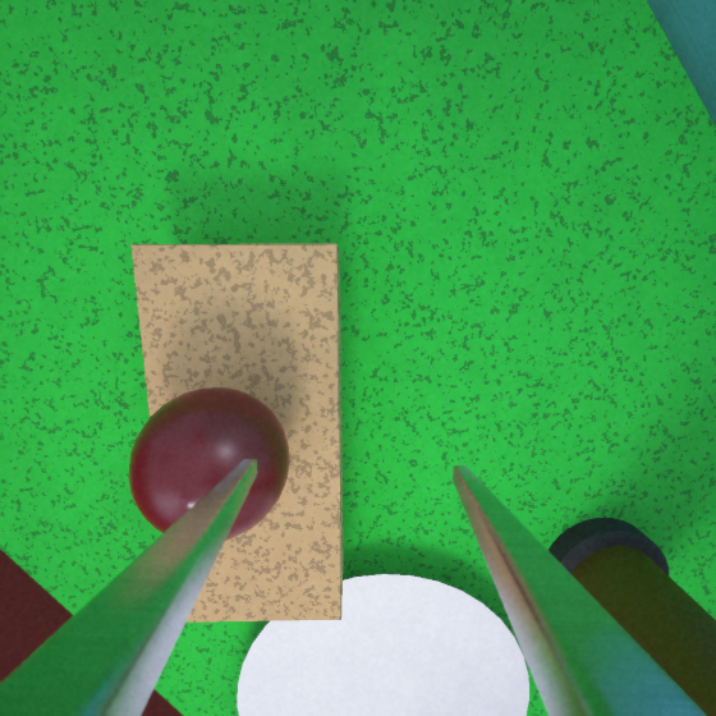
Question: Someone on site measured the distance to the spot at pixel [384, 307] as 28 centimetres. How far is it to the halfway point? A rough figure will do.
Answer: That would be 14 centimetres.

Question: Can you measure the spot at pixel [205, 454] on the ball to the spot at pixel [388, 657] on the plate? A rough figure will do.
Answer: It comes to 28 centimetres.

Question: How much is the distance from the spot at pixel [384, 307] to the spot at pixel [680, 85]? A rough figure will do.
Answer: I get 23 centimetres.

